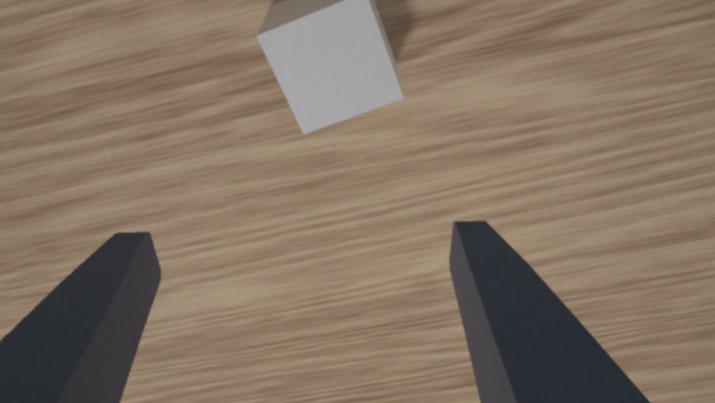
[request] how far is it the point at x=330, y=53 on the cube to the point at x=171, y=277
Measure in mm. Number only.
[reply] 210
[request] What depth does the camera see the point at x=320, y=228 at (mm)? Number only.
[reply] 351
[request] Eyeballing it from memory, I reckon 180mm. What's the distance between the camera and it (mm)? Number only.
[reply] 351
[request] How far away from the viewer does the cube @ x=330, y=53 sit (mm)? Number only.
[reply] 239
